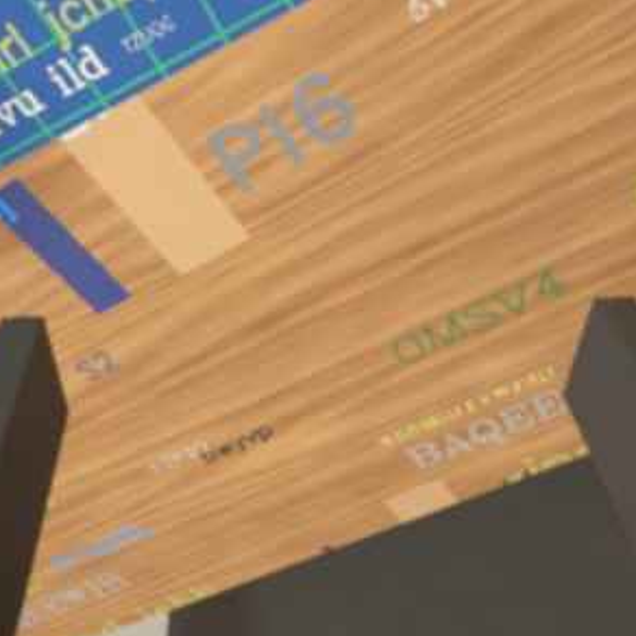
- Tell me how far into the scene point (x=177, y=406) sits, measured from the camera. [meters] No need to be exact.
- roughly 0.31 metres
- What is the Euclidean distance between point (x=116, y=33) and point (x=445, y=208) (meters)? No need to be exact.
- roughly 0.12 metres
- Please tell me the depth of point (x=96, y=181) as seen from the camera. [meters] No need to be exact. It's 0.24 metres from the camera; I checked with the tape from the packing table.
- 0.24 metres
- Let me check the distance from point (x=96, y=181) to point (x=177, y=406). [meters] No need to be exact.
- roughly 0.11 metres
